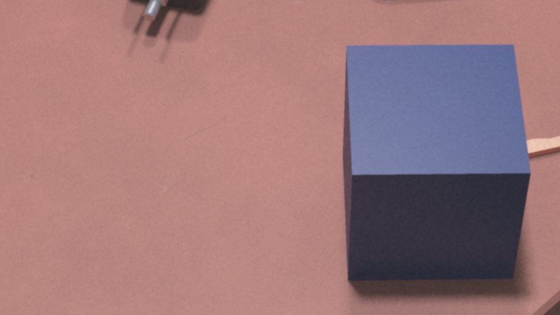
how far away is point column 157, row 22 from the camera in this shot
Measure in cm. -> It's 65.6 centimetres away.
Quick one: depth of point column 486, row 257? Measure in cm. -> That's 56.6 centimetres.
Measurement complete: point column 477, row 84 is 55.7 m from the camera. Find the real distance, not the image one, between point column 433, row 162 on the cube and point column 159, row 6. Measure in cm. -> Approximately 15.8 centimetres.
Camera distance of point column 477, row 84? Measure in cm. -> Roughly 55.7 centimetres. The 55.7 m figure must have the wrong number or unit.
